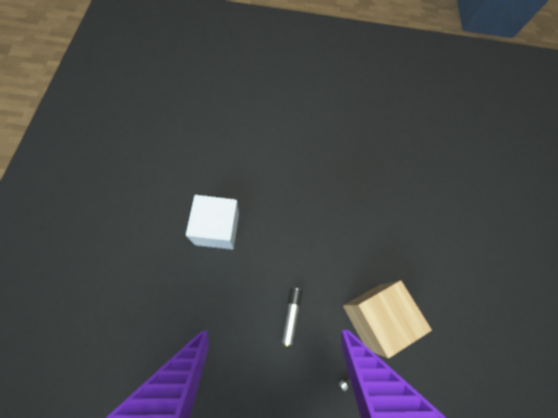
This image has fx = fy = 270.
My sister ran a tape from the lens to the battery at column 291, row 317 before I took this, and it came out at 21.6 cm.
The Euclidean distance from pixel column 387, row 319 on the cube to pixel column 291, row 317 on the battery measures 7.1 cm.
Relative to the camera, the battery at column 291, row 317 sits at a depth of 21.6 cm.
